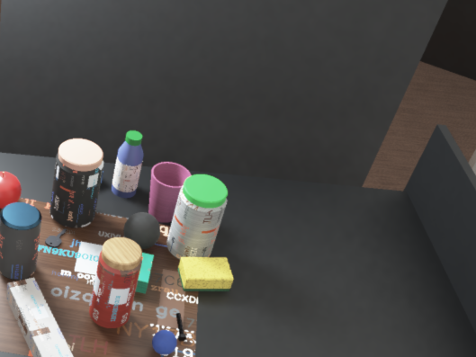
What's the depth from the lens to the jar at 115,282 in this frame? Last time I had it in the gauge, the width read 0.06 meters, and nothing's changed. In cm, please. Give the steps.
Physical size ~ 6.0 cm, as given
Edges: (95, 278), (136, 286)
Size in the image = sqrt((136 - 95)**2 + (286 - 278)**2) = 42 px
Focal length ~ 790 px
Distance from the camera = focal length * physical size / size in the image = 790 * 6.0 / 42 = 112.9 cm
